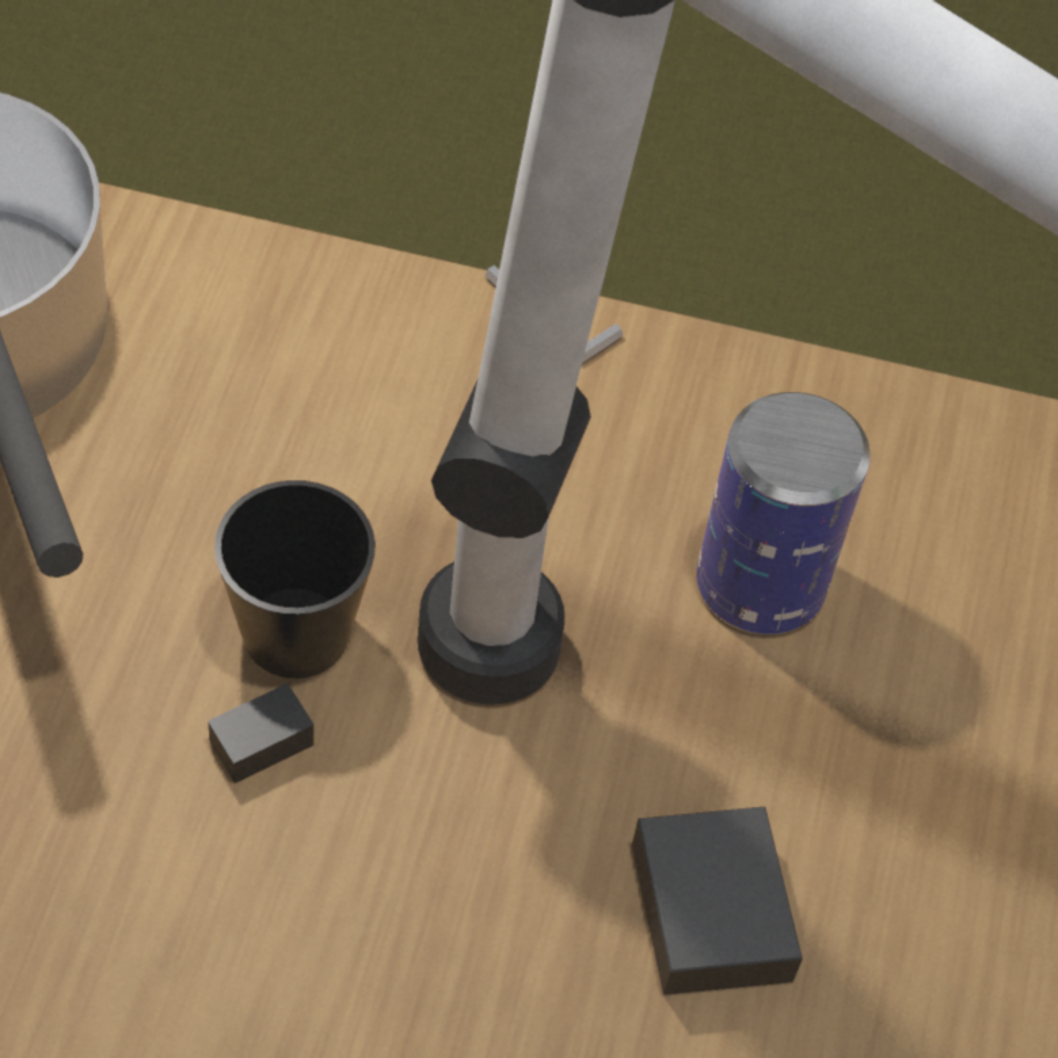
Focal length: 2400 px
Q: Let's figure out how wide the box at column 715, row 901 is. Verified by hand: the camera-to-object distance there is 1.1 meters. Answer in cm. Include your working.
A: Distance from the camera ~ 110.0 cm (as stated)
Opposite edges: (647, 914), (784, 886)
Apparent span = sqrt((784 - 647)**2 + (914 - 886)**2) = 140 px
Actual span = distance from the camera * apparent span / focal length = 110.0 * 140 / 2400 = 6.4 cm
